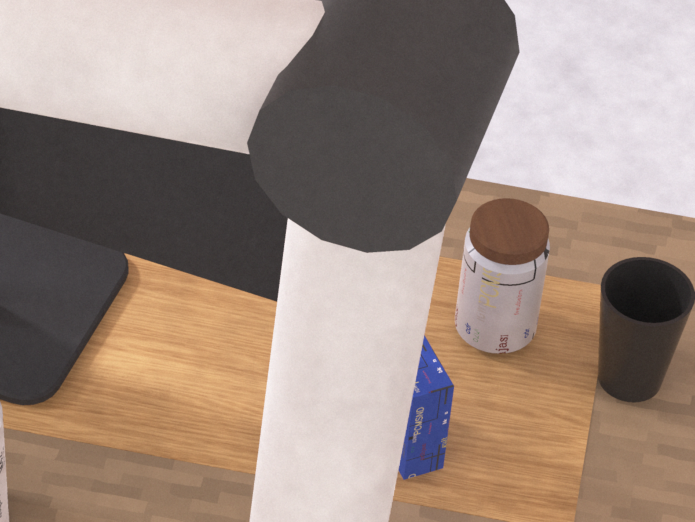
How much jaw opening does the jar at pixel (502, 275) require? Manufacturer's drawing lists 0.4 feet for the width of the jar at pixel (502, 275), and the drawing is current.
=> 0.4 feet
